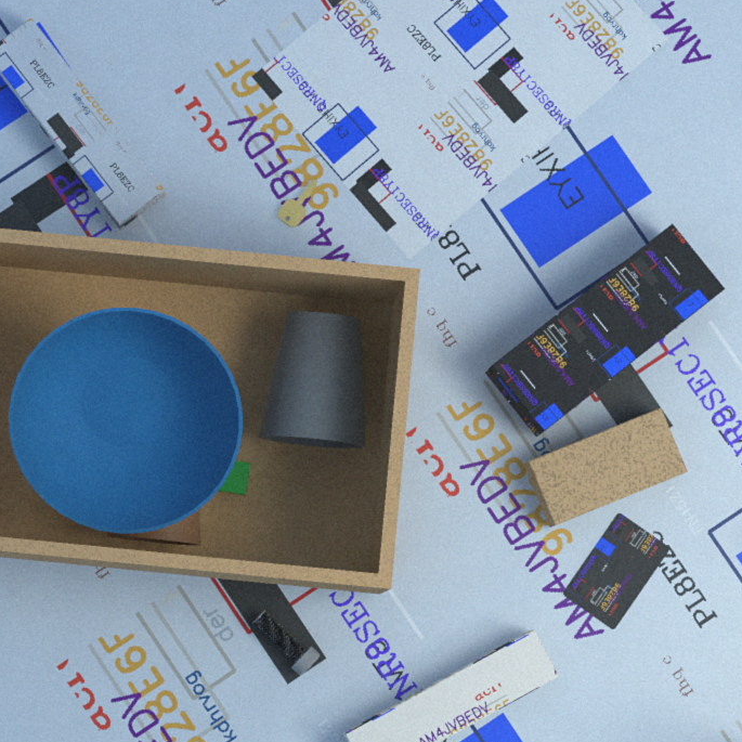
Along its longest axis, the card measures 0.08 m.
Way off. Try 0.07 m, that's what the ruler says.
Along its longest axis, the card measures 0.07 m.
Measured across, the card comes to 0.04 m.
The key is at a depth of 2.38 m.
